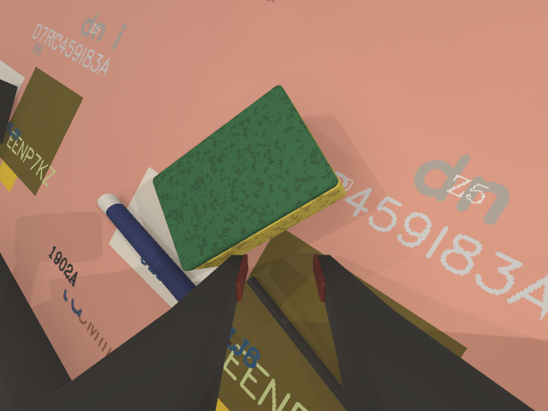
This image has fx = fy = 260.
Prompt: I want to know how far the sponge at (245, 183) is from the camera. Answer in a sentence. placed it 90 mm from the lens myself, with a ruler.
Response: The camera is 90 mm from the sponge at (245, 183).

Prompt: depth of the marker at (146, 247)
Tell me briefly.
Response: 125 mm from the camera.

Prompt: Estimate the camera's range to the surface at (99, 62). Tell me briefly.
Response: Depth: 174 mm.

